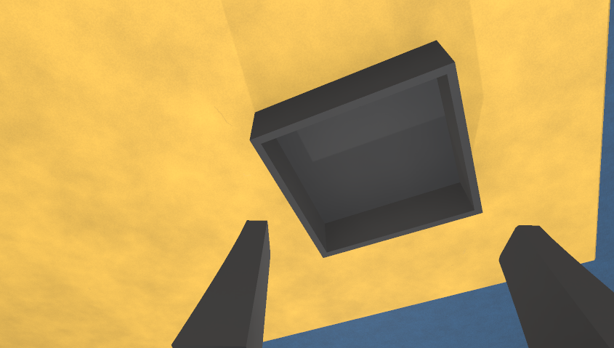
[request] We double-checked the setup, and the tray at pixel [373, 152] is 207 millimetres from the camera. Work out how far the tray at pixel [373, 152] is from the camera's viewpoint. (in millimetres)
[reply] 207
